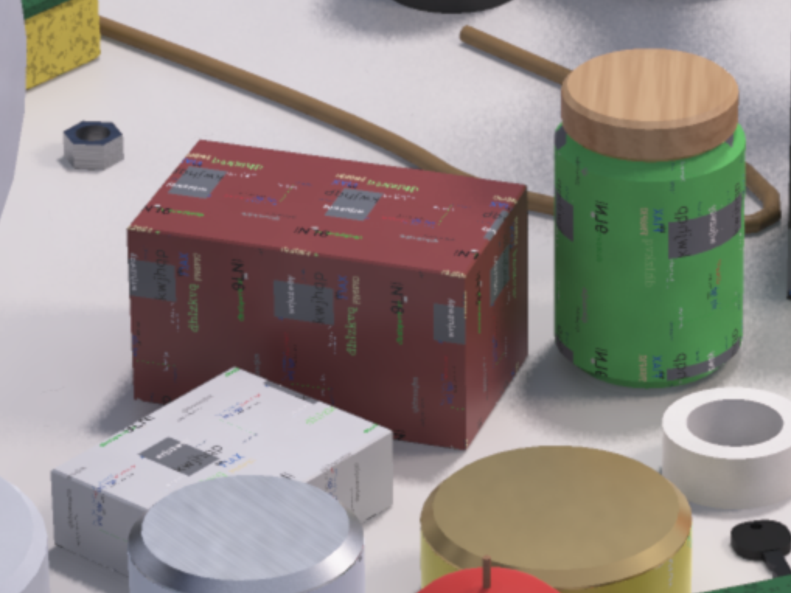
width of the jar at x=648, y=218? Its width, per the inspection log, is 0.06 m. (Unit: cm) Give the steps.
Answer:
Physical size = 6.0 cm (from the question)
Answer: 6.0 cm
